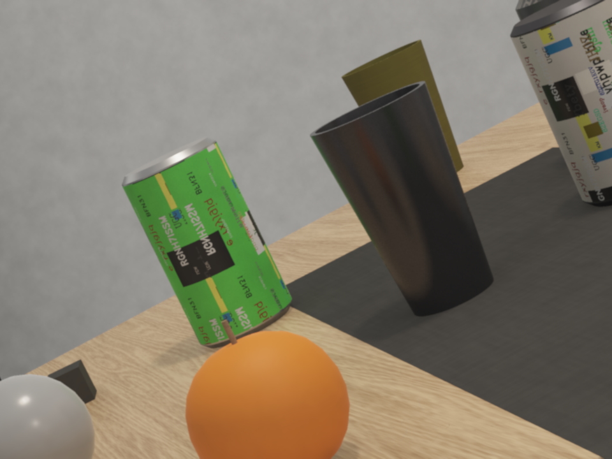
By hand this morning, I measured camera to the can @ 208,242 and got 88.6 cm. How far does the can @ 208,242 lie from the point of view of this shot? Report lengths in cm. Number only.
88.6
